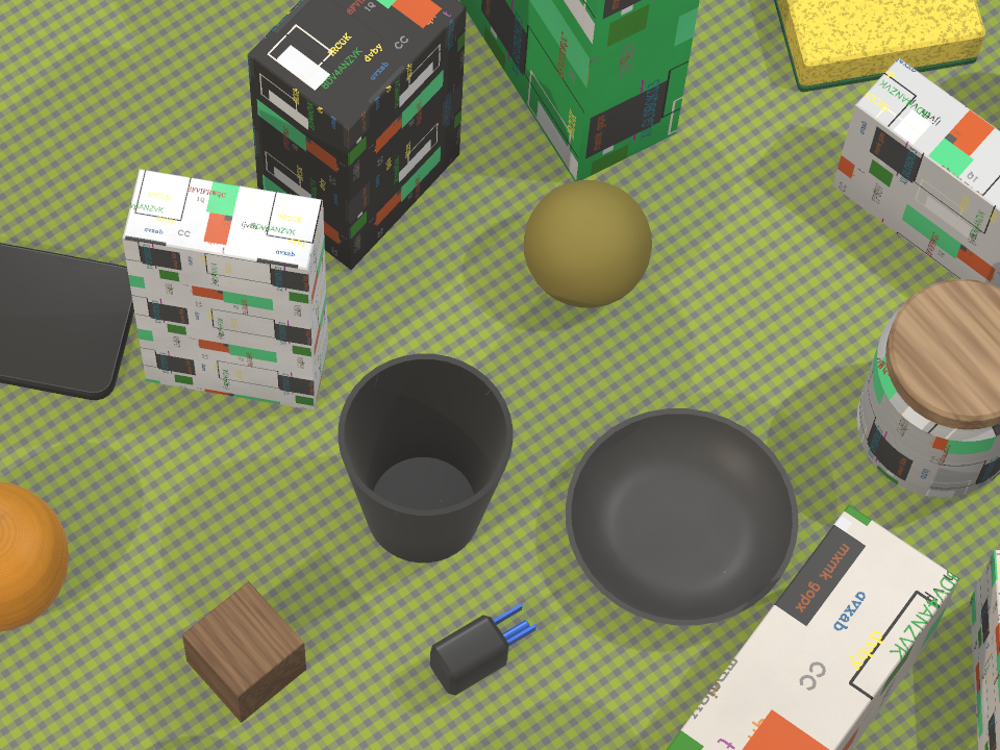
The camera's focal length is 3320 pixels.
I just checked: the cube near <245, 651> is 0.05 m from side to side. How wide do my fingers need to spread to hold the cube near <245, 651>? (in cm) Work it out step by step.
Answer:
Actual size ≈ 5.0 cm, as given
No estimate is needed, so the answer is 5.0 cm.
